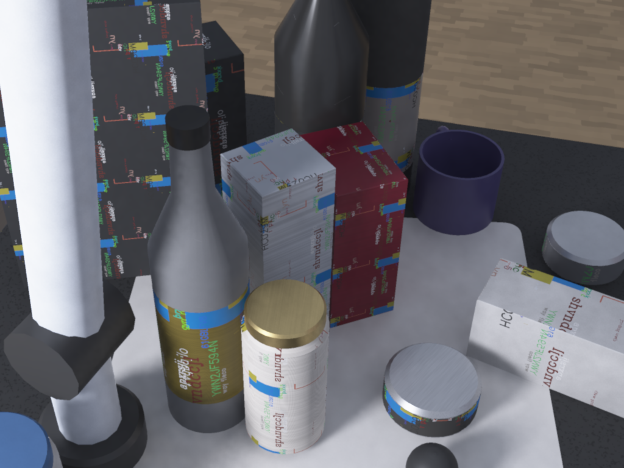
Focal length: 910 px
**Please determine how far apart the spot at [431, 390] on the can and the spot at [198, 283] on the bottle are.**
approx. 9.4in

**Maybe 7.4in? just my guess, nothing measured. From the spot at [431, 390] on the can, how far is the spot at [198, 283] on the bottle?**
approx. 9.4in

